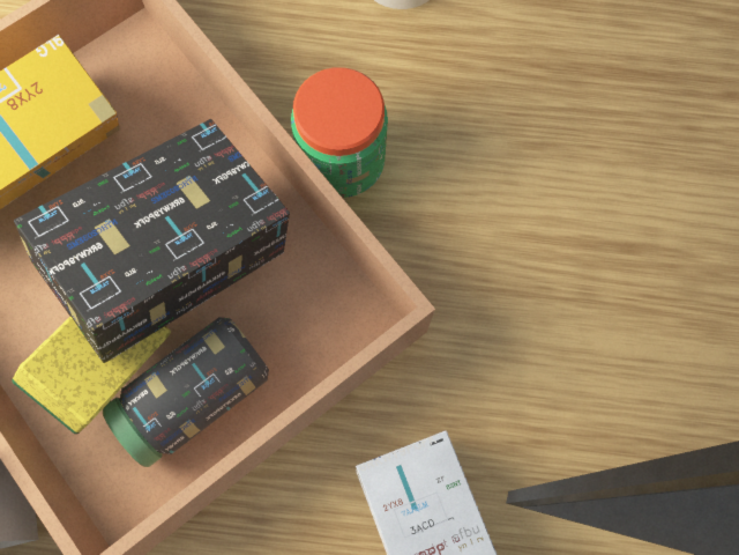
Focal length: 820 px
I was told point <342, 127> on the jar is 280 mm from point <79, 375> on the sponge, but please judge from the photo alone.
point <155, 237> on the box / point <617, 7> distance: 477 mm.
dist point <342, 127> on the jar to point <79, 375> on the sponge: 258 mm.
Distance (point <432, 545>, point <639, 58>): 466 mm.
